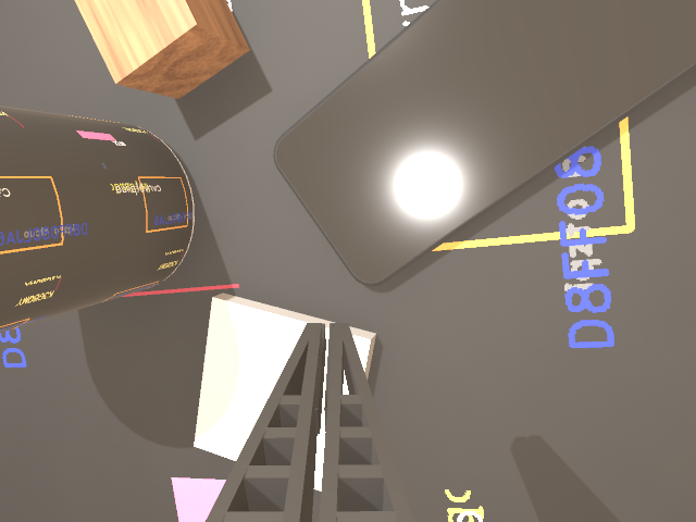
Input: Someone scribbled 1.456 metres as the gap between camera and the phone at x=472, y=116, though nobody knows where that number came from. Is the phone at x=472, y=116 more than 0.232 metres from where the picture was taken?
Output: no
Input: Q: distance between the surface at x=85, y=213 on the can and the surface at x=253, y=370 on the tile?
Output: 0.093 metres
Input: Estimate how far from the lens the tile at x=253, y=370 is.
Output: 0.224 metres
